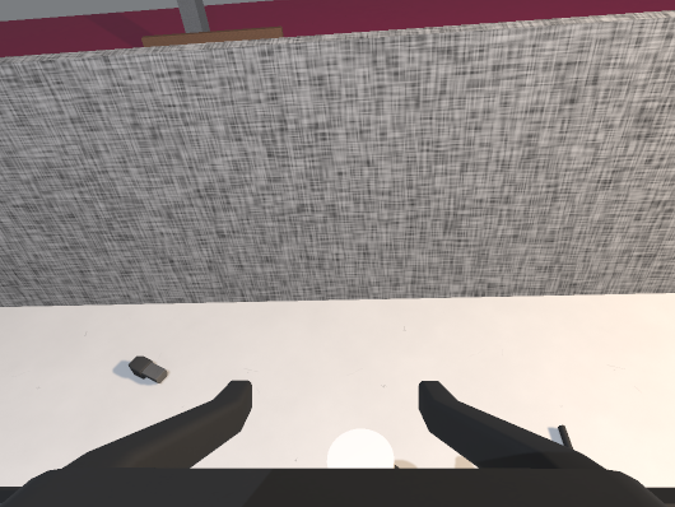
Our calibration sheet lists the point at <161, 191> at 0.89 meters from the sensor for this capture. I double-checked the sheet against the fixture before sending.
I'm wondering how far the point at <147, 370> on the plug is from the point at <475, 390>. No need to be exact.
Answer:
I get 0.33 meters.
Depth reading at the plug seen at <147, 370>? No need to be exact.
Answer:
The depth is 0.54 meters.
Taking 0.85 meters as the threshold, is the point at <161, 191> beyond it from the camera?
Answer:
Yes.
